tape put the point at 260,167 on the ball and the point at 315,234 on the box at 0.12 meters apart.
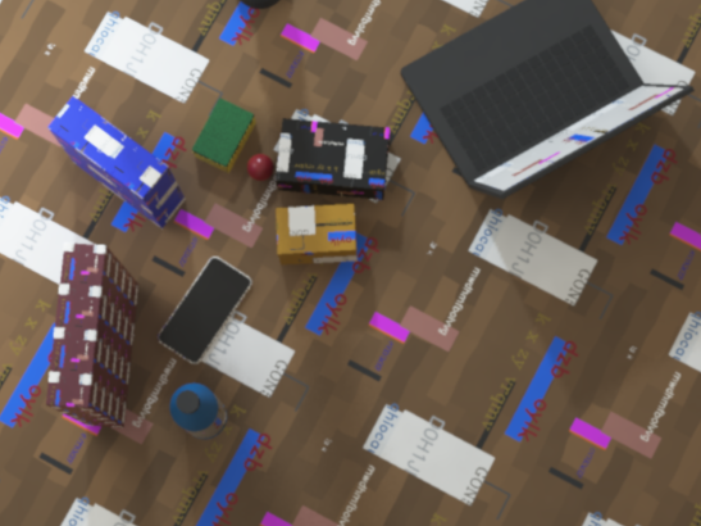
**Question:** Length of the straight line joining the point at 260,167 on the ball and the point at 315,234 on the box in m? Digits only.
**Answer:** 0.12

